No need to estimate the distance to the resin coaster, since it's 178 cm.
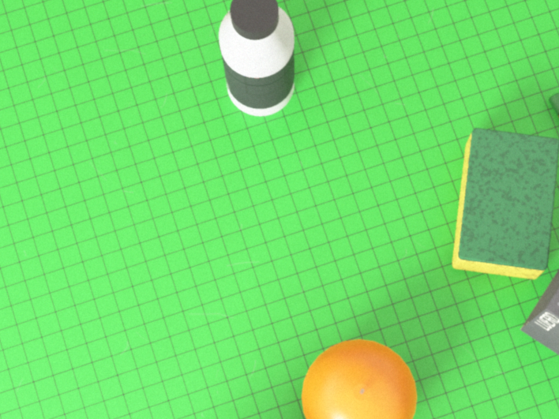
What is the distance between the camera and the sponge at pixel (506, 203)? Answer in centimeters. 84.1
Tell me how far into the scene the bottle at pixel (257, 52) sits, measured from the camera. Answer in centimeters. 79.3
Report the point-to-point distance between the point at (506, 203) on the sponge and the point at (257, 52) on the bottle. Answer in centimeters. 19.8
